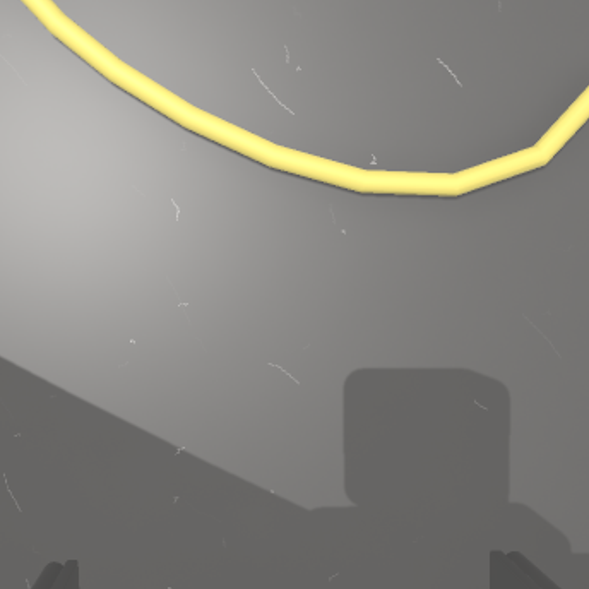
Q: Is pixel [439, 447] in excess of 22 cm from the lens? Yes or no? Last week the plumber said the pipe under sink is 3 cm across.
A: no
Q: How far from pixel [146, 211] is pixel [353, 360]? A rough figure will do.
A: 7 cm
